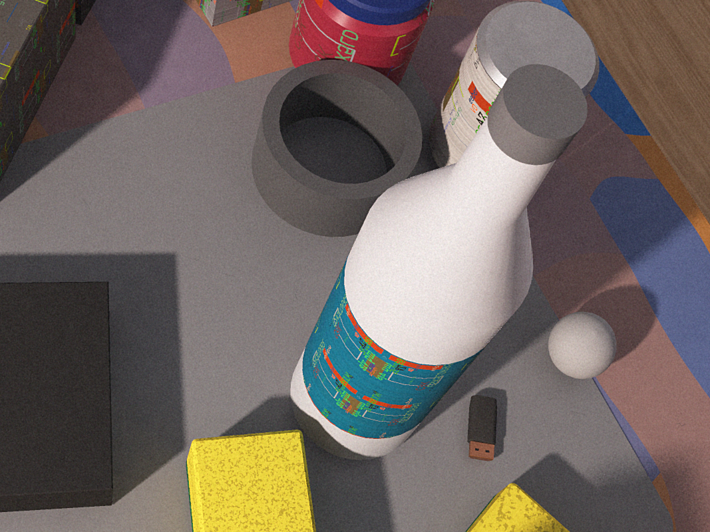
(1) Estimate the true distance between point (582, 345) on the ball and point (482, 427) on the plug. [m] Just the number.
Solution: 0.075
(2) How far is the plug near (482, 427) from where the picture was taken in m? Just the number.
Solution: 0.641
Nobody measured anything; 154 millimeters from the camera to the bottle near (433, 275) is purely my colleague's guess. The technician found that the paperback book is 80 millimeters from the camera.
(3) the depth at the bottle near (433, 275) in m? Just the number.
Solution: 0.445
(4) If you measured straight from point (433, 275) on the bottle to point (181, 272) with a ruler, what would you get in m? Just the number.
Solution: 0.245
